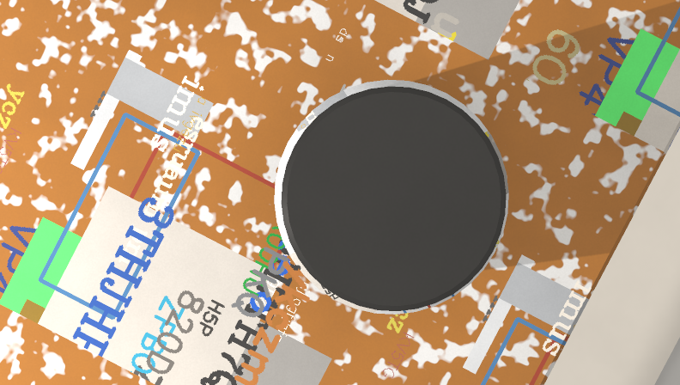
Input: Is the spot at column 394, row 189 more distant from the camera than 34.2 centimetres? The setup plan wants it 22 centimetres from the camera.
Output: yes
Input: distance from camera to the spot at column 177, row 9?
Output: 55.3 centimetres
